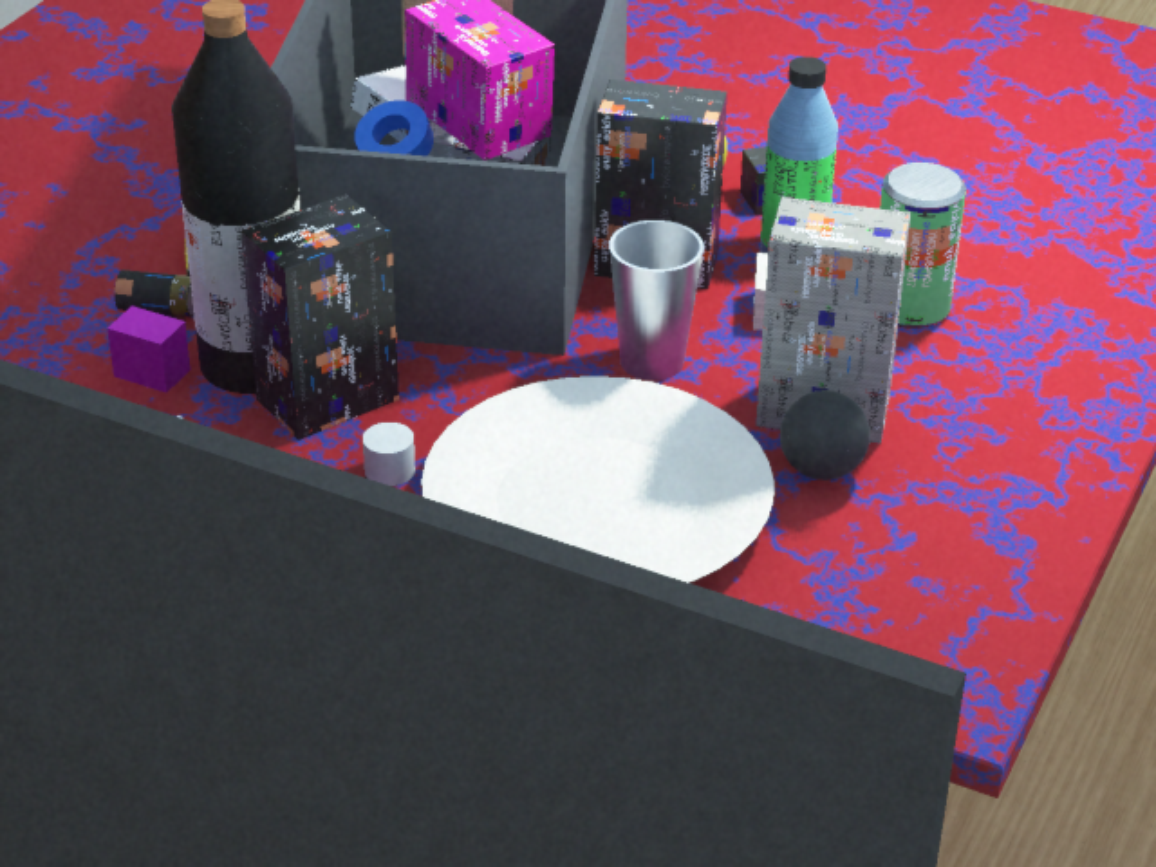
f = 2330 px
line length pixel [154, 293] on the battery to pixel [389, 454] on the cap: 0.3 m
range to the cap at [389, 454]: 1.71 m
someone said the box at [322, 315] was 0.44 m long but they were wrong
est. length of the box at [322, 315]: 0.17 m
